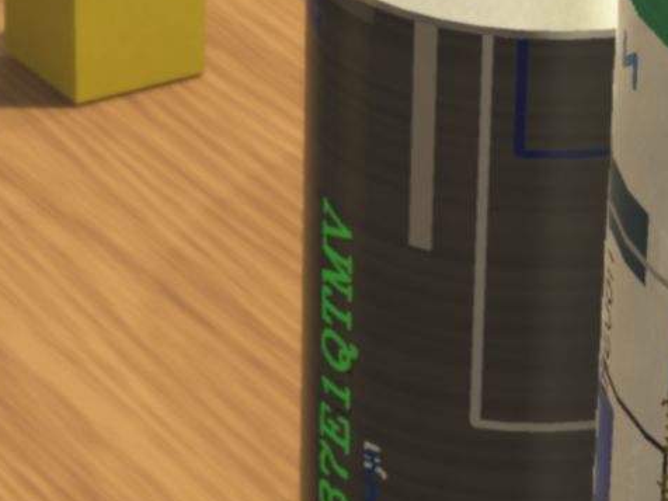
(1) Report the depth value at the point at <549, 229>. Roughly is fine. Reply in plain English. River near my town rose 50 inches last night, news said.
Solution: The depth is 18 inches.
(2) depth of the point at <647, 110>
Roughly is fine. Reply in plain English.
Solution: Close to 16 inches.
